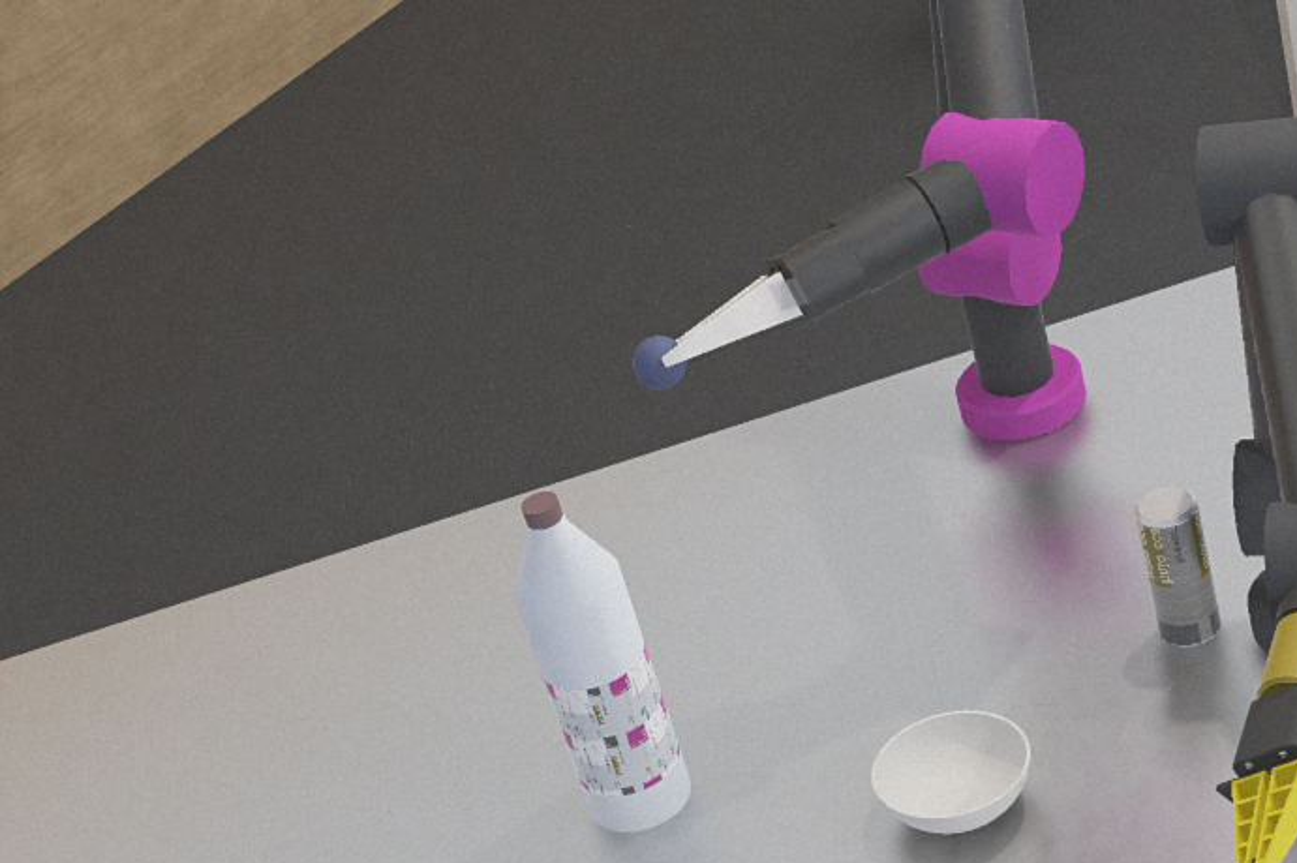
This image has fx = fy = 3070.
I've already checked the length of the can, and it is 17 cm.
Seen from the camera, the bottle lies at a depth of 300 cm.
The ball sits 296 cm from the camera.
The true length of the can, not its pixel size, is 17 cm.
